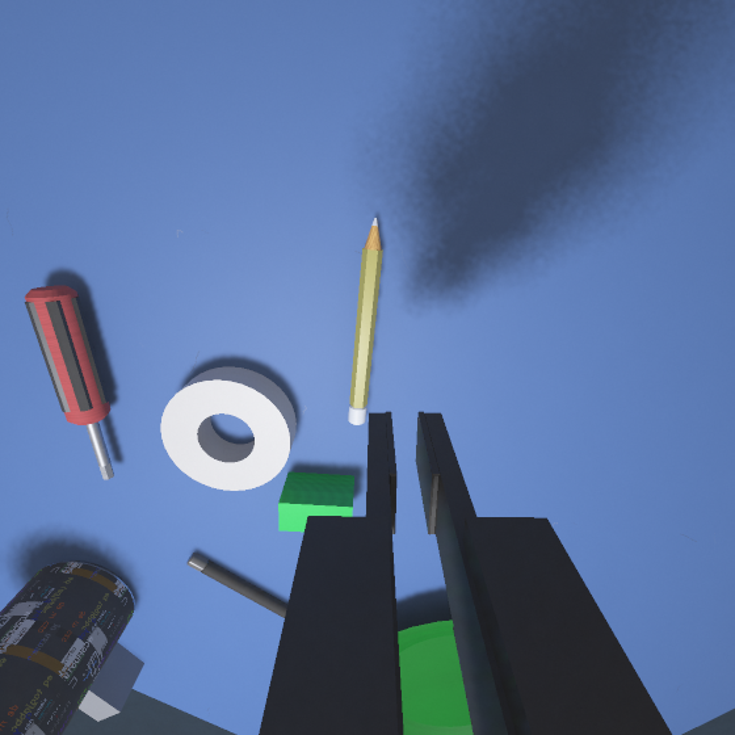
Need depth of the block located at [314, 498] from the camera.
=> About 222 mm.
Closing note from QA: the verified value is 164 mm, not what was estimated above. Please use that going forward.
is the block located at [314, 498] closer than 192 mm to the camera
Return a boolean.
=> True
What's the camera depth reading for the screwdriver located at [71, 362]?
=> About 143 mm.
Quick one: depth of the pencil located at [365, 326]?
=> About 146 mm.
